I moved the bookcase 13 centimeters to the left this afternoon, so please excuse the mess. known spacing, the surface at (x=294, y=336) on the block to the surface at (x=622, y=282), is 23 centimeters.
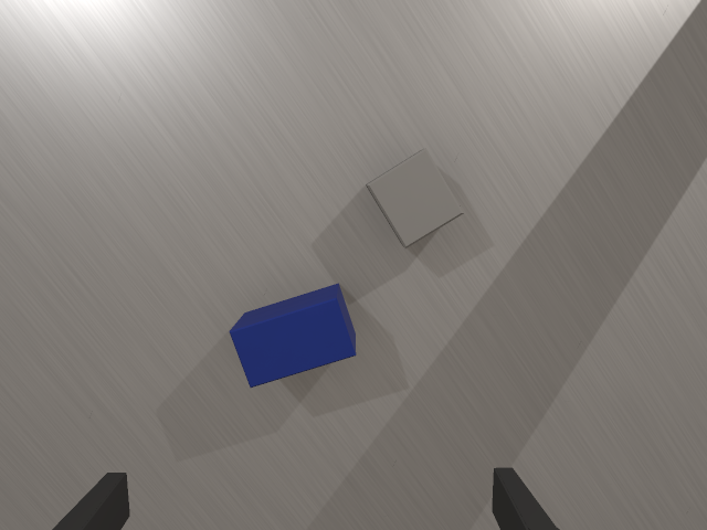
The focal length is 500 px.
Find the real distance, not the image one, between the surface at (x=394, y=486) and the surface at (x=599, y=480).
15 centimeters.
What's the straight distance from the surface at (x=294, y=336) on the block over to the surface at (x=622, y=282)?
23 centimeters.
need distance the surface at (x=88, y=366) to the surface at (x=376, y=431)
21 centimeters.
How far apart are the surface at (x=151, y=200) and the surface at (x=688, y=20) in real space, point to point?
37 centimeters.
